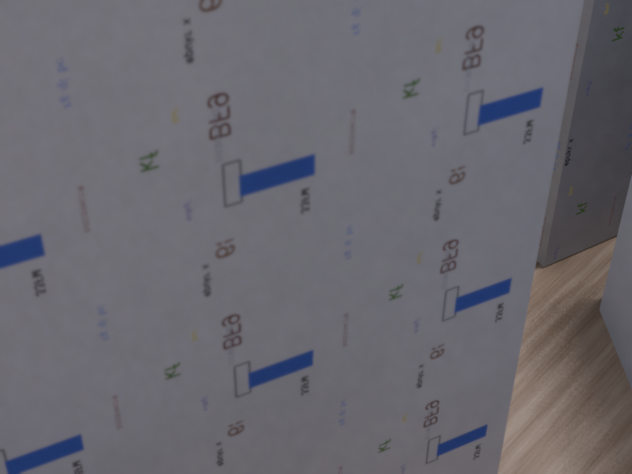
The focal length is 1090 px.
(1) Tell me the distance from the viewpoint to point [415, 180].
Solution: Point [415, 180] sits 21.5 centimeters from the camera.
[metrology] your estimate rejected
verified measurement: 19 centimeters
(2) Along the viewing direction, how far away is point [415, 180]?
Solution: The depth at point [415, 180] is 19 centimeters.
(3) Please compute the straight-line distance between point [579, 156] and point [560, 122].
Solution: Going straight from point [579, 156] to point [560, 122] covers 15.5 centimeters.
